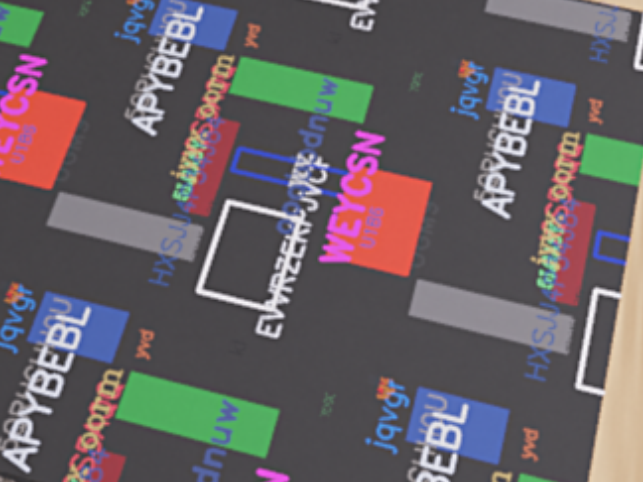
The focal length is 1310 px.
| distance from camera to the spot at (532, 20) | 32.6 cm. |
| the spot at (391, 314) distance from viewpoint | 29 cm. |
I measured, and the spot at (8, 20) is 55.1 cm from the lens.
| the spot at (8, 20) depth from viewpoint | 55.1 cm. |
